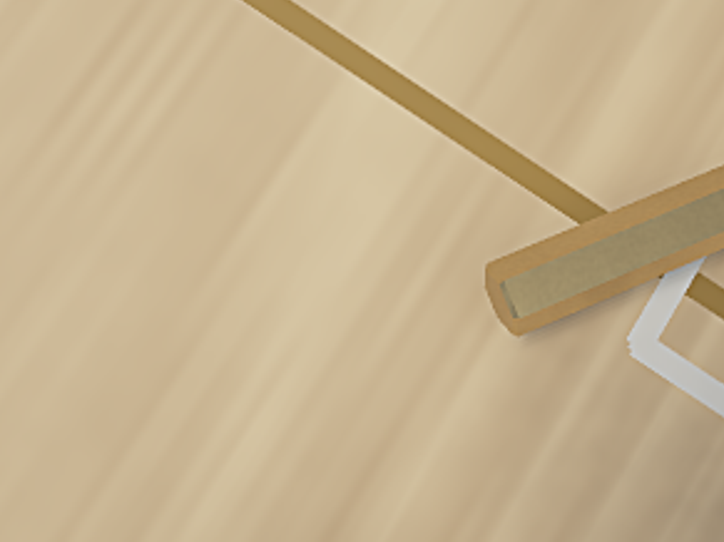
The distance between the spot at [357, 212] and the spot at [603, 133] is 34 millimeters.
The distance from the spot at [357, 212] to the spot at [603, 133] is 34 millimeters.
